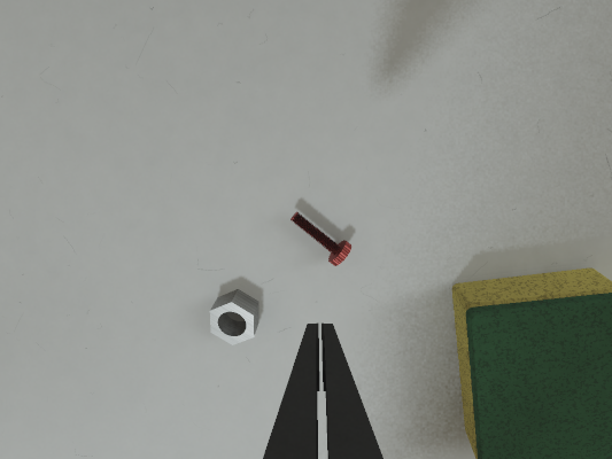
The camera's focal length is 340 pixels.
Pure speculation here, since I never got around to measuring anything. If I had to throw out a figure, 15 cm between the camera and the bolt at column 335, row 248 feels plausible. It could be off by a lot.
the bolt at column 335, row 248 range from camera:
18 cm
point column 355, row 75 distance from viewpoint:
16 cm
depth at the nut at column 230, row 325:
21 cm
